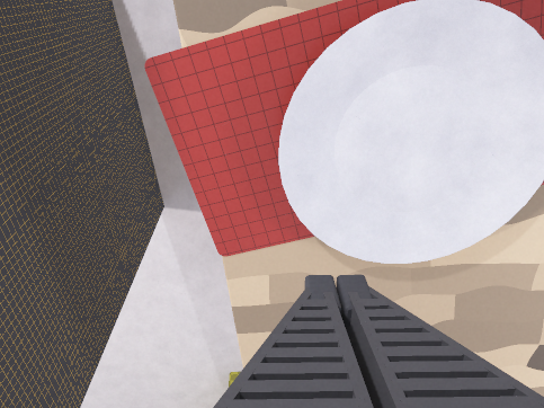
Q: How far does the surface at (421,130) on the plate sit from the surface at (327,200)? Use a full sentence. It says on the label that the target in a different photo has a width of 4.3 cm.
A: The segment joining the surface at (421,130) on the plate and the surface at (327,200) has a length of 11.5 cm.
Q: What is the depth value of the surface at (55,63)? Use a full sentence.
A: In camera coordinates, the surface at (55,63) has a depth of 70.5 cm.
